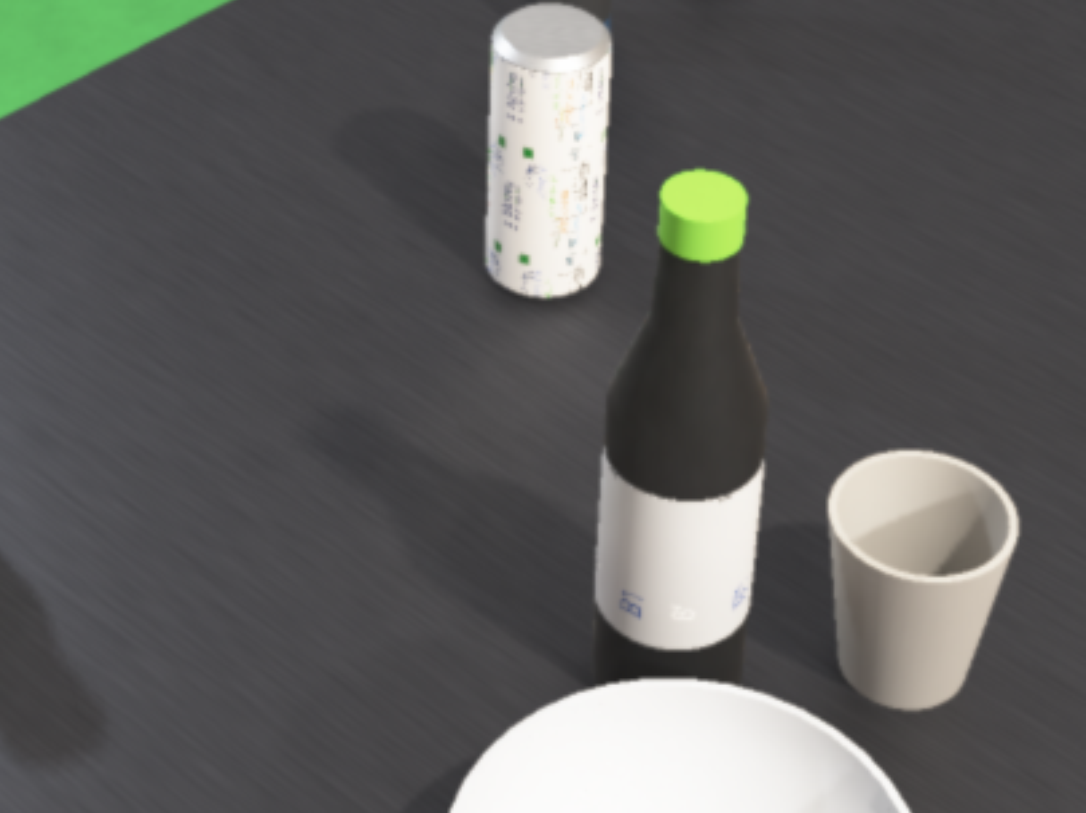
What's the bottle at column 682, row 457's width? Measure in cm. ~5.8 centimeters
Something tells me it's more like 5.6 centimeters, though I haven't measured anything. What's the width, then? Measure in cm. ~5.8 centimeters
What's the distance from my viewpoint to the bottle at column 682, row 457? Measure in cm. ~98.9 centimeters
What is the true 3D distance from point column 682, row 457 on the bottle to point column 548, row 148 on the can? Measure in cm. ~26.2 centimeters
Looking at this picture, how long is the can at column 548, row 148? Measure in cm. ~13.9 centimeters
